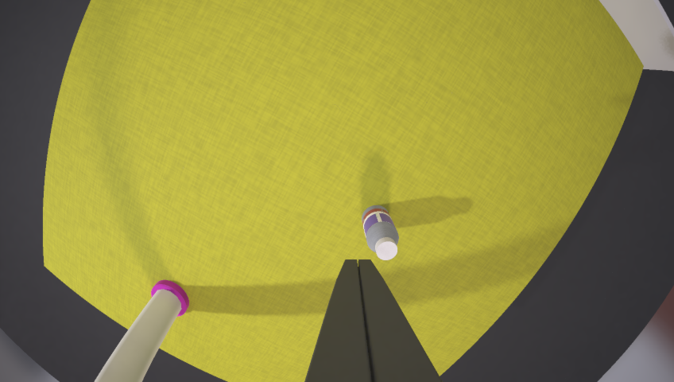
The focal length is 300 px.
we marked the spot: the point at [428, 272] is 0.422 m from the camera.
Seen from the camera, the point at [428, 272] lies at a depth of 0.422 m.
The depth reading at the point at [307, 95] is 0.342 m.
